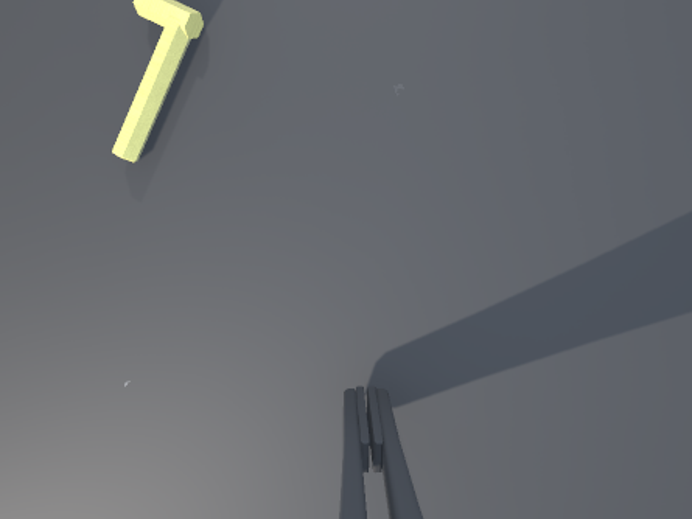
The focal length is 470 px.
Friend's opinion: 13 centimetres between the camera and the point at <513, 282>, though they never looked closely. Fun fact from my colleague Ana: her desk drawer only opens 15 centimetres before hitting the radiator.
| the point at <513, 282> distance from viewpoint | 12.2 centimetres |
